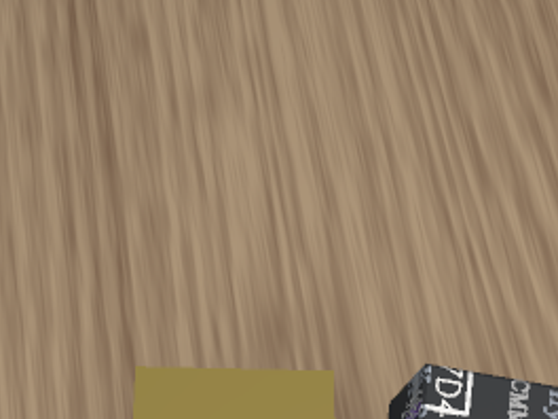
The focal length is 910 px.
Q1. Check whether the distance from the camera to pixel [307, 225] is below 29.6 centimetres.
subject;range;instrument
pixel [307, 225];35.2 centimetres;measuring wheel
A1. No

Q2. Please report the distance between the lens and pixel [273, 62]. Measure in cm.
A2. 37.8 centimetres

